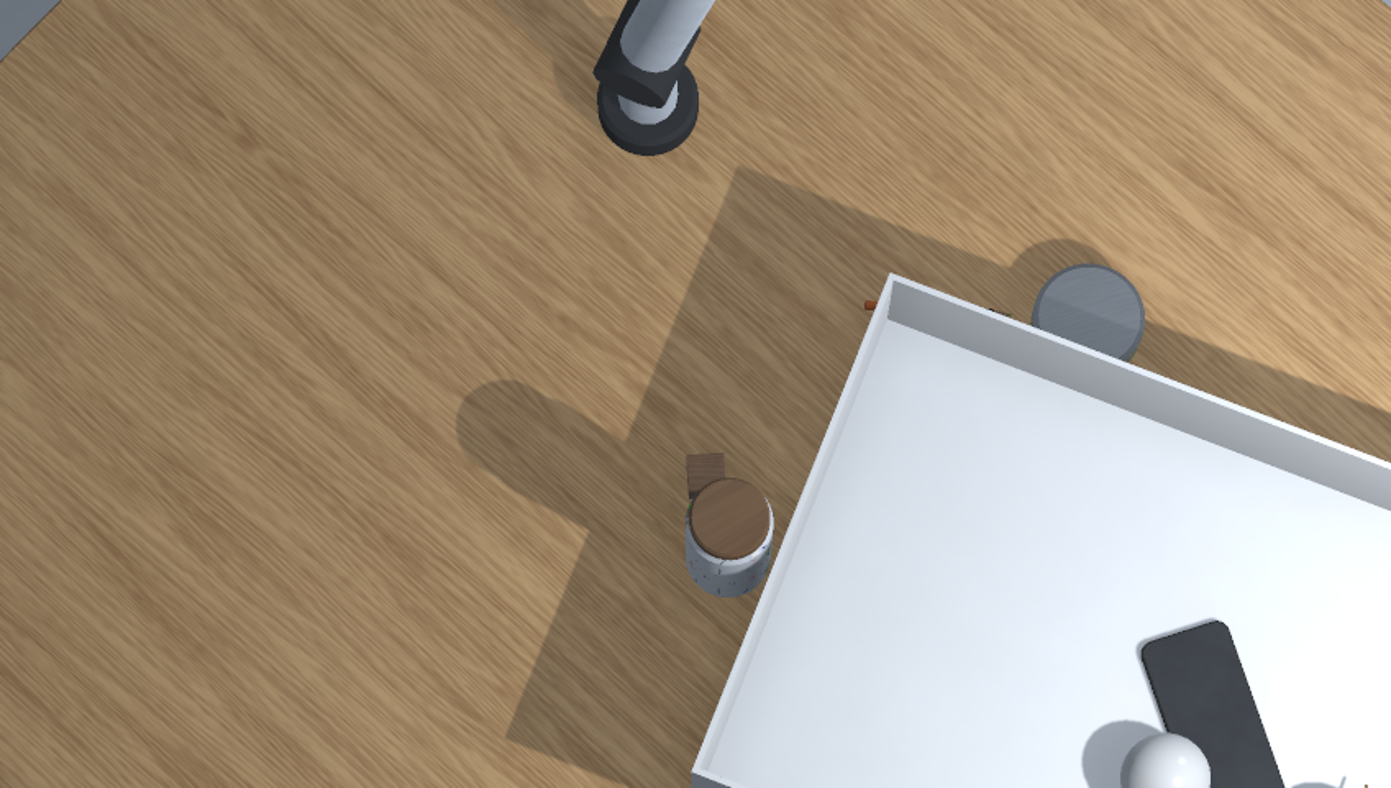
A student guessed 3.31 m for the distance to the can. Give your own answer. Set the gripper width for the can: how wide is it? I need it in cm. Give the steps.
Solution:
Distance from the camera ≈ 378.7 cm
Edge pixels: (1044, 287), (1143, 324)
Apparent size = √((1143 - 1044)² + (324 - 287)²) = 106 px
Focal length ≈ 5020 px
Physical size = distance from the camera × apparent size / focal length = 378.7 × 106 / 5020 = 8.0 cm
